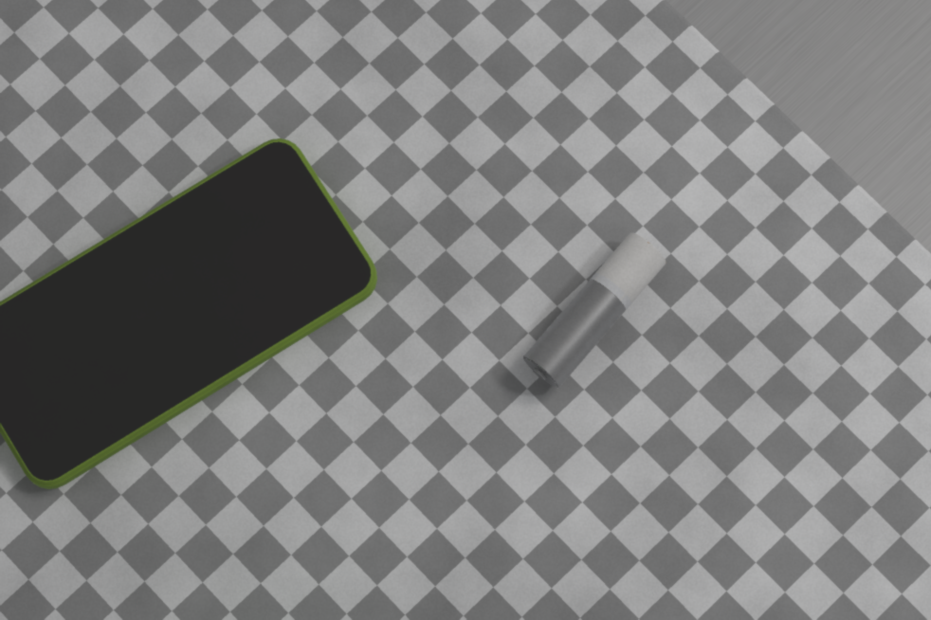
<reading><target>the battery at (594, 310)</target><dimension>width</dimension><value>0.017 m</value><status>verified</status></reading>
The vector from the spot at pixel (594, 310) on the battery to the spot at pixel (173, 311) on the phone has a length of 0.159 m.
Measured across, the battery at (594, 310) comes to 0.017 m.
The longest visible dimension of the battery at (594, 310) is 0.065 m.
